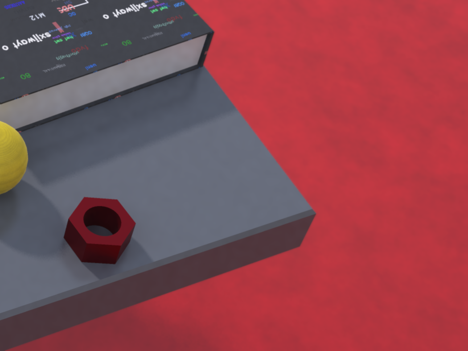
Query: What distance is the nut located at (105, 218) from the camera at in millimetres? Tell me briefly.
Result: Seen from the camera, the nut located at (105, 218) lies at a depth of 514mm.
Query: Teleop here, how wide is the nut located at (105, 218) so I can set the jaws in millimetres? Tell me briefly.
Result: Width-wise, the nut located at (105, 218) comes in at 27mm.
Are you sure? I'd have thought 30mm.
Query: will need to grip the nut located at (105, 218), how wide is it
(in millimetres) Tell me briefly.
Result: For the nut located at (105, 218), the width is 27mm.
